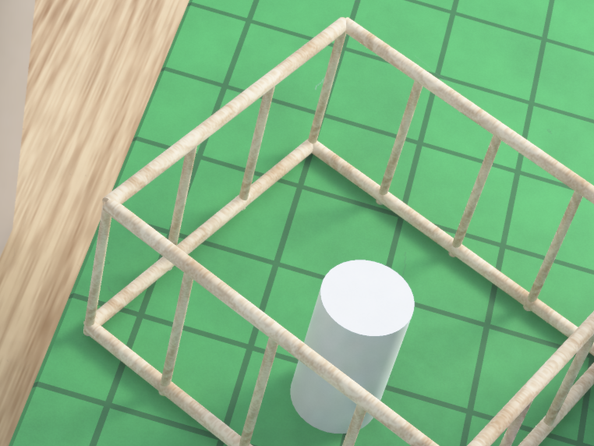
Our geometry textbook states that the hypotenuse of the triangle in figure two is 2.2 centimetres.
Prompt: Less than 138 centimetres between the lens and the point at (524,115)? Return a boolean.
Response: True

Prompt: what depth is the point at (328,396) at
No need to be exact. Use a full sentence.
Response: Seen from the camera, the point at (328,396) lies at a depth of 83 centimetres.

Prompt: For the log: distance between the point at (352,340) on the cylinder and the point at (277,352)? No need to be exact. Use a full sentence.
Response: From the point at (352,340) on the cylinder to the point at (277,352) it is 8 centimetres.

